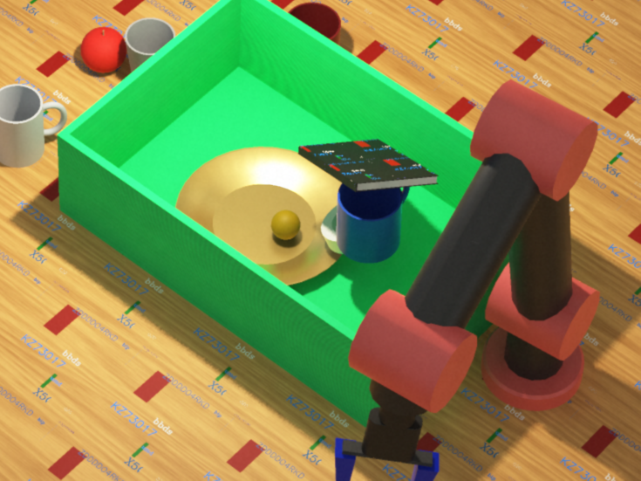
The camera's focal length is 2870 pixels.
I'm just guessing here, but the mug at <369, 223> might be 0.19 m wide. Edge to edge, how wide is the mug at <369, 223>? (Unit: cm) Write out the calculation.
Depth ≈ 400.0 cm
Opposite edges: (337, 222), (400, 225)
Span in pixels = √((400 − 337)² + (225 − 222)²) = 63 px
Real span = depth × span in pixels ÷ focal length = 400.0 × 63 ÷ 2870 = 8.8 cm
